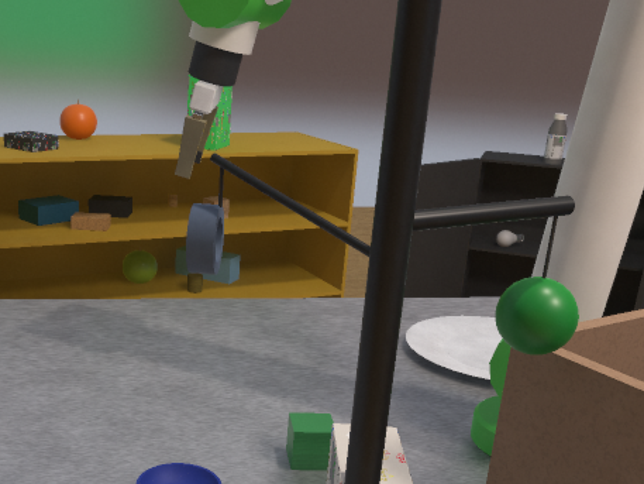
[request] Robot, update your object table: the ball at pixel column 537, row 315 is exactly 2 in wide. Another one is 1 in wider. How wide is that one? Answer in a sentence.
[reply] That comes to 3 in.
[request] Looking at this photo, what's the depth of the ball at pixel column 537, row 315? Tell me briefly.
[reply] 21 in.
